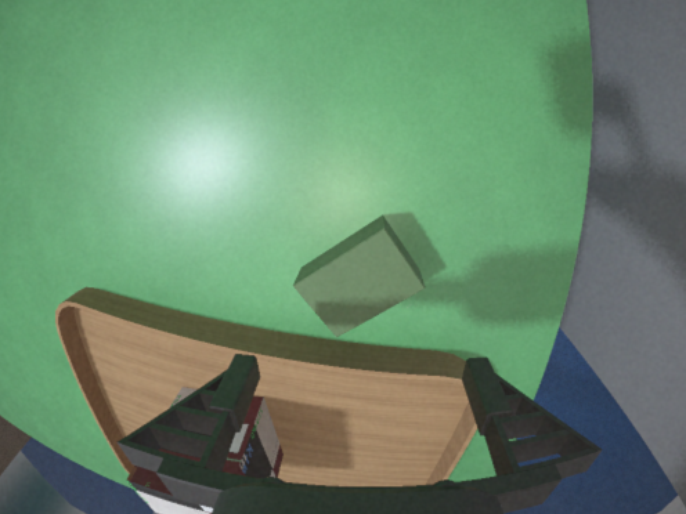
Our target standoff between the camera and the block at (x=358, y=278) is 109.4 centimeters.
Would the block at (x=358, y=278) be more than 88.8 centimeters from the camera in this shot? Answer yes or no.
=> no
